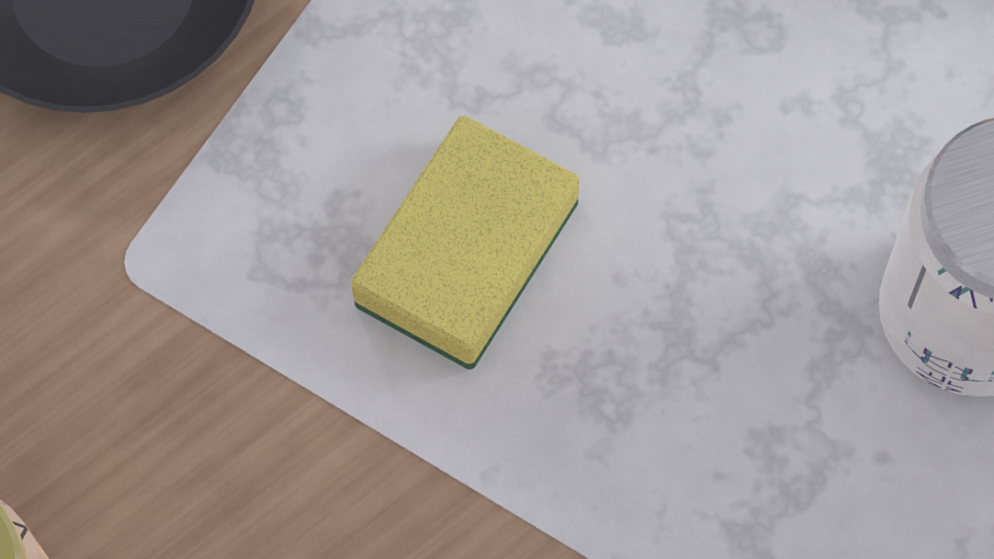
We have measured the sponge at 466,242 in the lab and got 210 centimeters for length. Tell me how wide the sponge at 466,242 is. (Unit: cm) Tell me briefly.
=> Just about 6.3 centimeters.
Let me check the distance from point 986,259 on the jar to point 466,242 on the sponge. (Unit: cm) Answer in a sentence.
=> It's about 22.3 centimeters.
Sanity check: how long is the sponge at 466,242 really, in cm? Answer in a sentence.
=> 210 centimeters can't be right. It looks like about 9.5 centimeters.
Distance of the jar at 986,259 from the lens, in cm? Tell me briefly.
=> Estimated at 90.1 centimeters.
